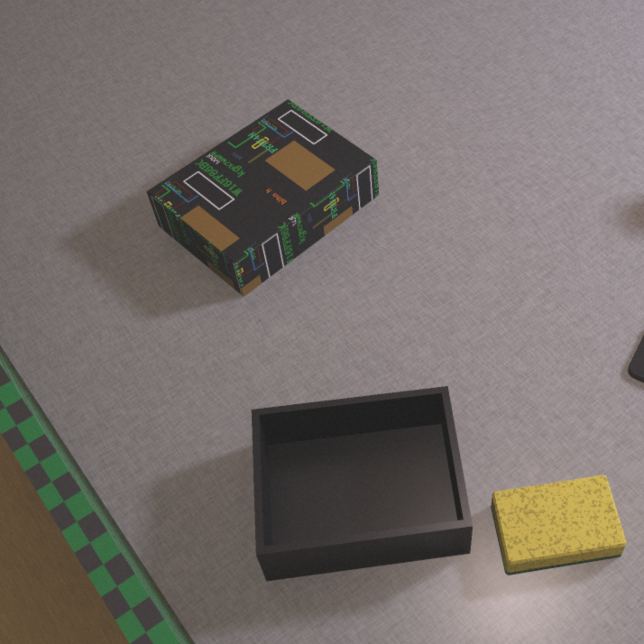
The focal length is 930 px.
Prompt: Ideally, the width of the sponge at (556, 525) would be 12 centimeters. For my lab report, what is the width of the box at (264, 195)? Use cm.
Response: 21.9 cm.

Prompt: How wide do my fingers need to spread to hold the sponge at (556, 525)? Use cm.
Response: 7.5 cm.

